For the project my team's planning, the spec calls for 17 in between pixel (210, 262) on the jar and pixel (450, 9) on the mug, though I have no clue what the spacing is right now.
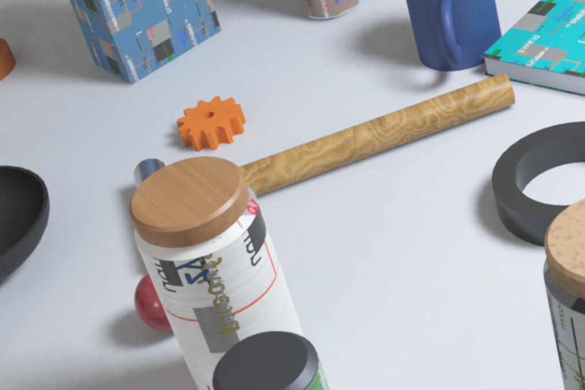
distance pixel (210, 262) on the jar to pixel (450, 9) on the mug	14 in
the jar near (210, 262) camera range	28 in
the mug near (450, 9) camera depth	39 in
